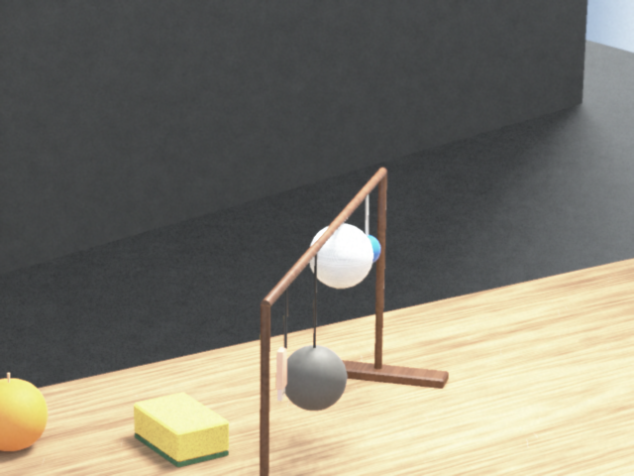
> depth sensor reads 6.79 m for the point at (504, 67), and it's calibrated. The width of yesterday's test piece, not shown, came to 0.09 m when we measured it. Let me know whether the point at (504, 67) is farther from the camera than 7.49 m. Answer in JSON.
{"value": false}
